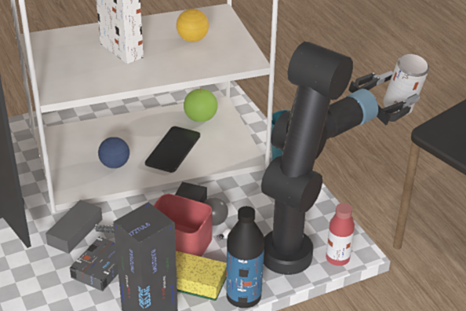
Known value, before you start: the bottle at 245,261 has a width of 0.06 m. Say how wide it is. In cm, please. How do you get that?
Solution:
Actual size = 6.0 cm (your figure)
Answer: 6.0 cm
